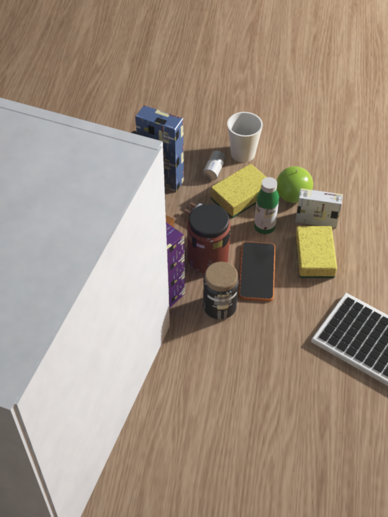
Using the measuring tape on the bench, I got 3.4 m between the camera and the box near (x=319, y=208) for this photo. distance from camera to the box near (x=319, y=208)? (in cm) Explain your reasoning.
Depth = 340.0 cm (from the question)
Answer: 340.0 cm
